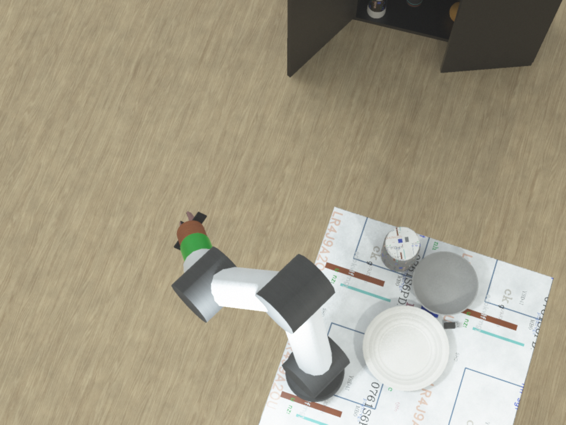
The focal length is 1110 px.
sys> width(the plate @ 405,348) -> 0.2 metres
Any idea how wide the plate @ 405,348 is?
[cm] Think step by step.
Physical size = 20.0 cm (as stated)
Answer: 20.0 cm
